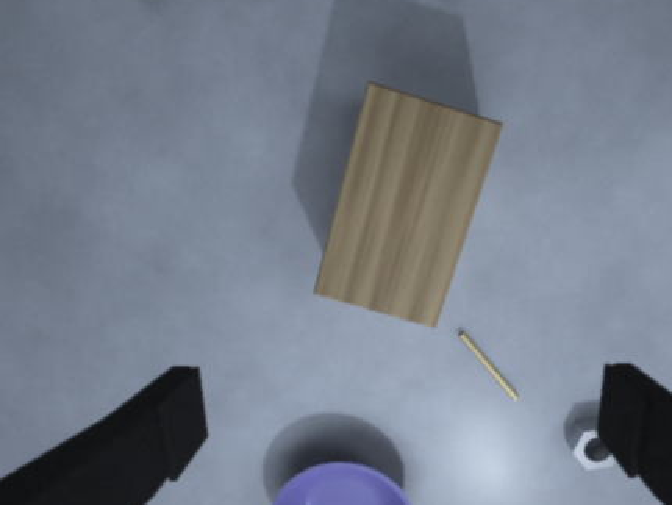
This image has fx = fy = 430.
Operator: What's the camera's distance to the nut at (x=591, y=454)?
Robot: 0.236 m.
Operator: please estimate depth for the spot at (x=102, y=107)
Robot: 0.254 m.
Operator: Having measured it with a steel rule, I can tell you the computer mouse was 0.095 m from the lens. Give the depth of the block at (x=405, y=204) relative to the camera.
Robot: 0.187 m.
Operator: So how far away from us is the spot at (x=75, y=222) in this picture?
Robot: 0.268 m.
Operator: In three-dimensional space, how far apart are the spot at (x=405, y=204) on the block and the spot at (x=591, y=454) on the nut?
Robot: 0.196 m.
